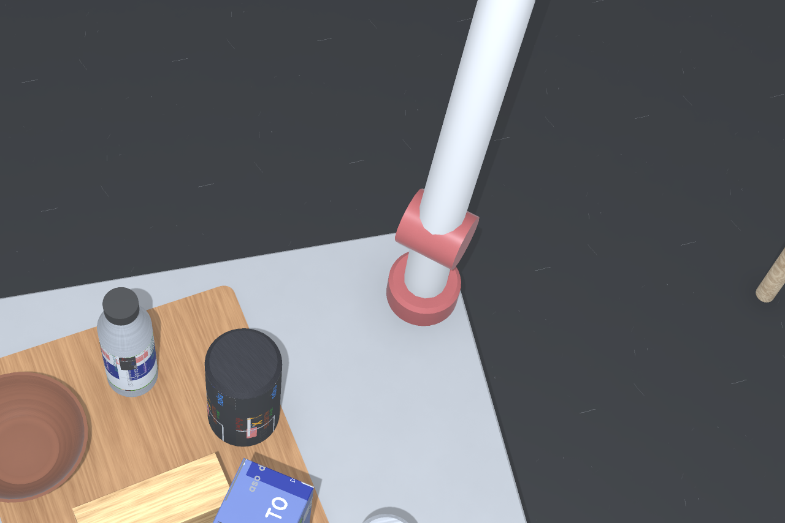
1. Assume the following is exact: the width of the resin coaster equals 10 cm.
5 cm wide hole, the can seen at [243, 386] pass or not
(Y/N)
N
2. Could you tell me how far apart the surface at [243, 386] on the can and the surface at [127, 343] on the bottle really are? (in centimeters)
11
